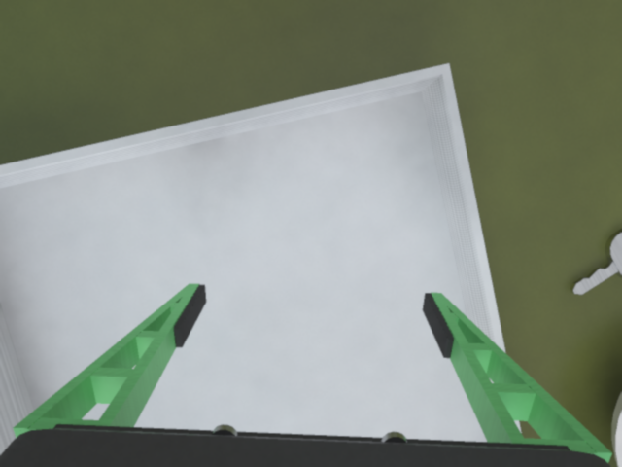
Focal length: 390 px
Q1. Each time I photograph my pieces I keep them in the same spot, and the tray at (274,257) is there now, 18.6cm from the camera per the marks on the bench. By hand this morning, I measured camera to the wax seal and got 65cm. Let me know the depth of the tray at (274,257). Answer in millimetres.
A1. 186 millimetres

